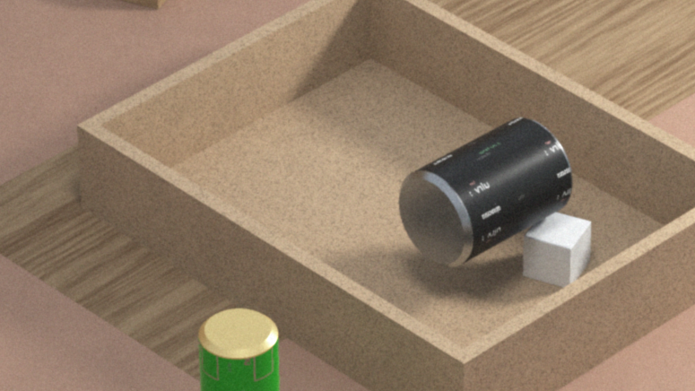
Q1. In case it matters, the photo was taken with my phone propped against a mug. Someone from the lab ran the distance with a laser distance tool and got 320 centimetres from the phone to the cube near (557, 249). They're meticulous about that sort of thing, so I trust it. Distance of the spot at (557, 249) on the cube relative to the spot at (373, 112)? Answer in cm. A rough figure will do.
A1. Approx. 26 centimetres

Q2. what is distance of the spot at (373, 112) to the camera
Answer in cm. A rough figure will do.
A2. Approx. 340 centimetres

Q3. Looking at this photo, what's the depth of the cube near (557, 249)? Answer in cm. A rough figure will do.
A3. 320 centimetres

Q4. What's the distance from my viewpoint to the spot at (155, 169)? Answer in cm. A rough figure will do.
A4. Approx. 322 centimetres

